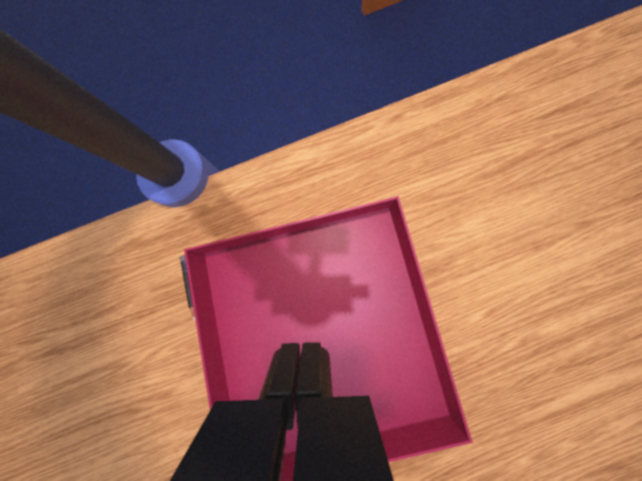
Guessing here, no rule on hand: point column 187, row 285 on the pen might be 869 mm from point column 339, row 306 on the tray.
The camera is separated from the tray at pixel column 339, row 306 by 296 mm.
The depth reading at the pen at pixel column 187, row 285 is 303 mm.
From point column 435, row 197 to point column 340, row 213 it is 135 mm.
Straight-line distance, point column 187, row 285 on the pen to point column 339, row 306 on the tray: 196 mm.
